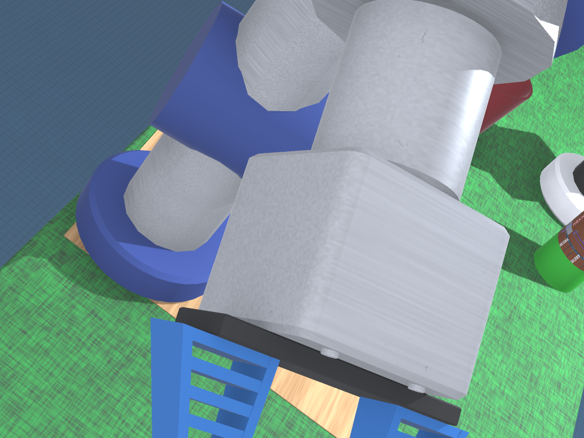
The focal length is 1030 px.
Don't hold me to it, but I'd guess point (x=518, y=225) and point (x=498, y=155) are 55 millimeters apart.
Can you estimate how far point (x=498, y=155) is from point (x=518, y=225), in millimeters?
110
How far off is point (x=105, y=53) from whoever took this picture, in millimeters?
2414
